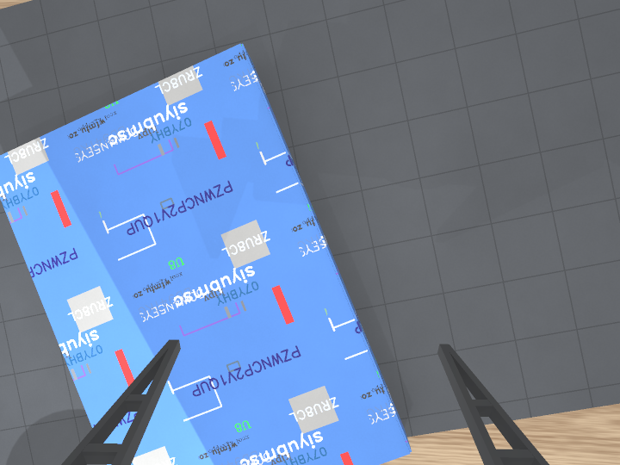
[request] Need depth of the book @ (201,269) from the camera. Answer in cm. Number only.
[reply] 18
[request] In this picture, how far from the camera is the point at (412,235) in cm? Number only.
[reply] 19.3
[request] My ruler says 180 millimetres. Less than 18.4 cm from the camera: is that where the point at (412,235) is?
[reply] Yes
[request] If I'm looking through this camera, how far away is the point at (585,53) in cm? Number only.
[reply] 17.2
